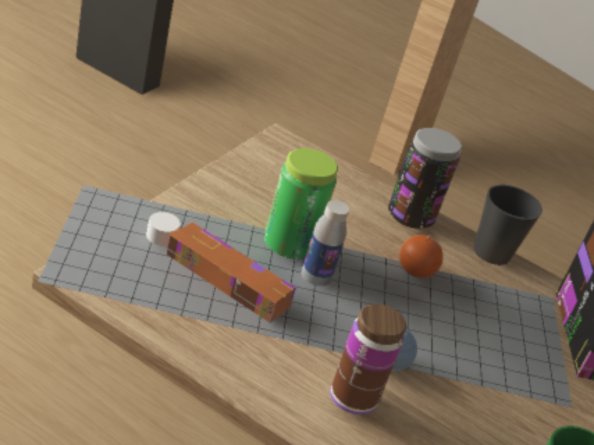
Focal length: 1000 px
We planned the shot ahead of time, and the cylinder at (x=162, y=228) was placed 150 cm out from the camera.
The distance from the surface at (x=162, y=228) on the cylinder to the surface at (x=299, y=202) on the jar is 21 cm.
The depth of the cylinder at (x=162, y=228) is 150 cm.
